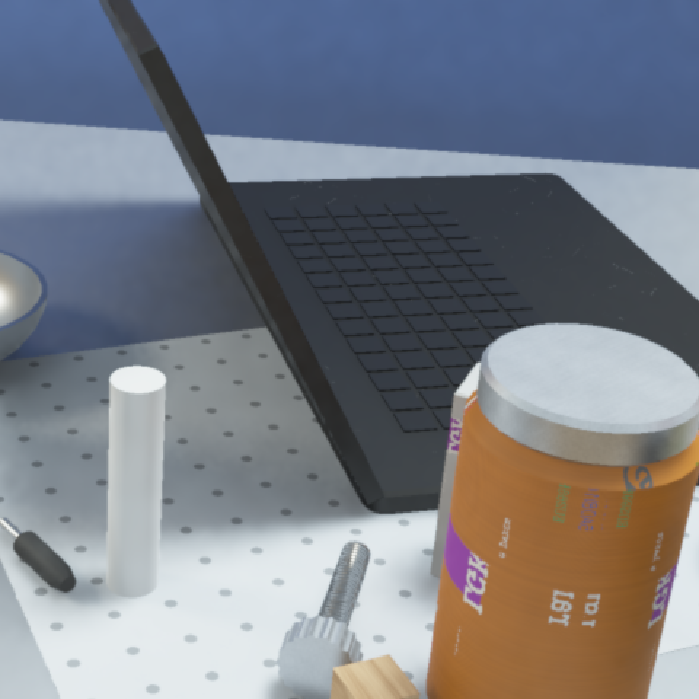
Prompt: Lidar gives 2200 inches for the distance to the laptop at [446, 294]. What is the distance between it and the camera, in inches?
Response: Roughly 32.2 inches. The 2200 inches figure must have the wrong number or unit.

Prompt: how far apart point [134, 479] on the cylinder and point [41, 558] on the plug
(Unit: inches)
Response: 2.2 inches

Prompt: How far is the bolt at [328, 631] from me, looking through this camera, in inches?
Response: 20.7 inches

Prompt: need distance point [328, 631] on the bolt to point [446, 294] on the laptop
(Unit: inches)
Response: 12.8 inches

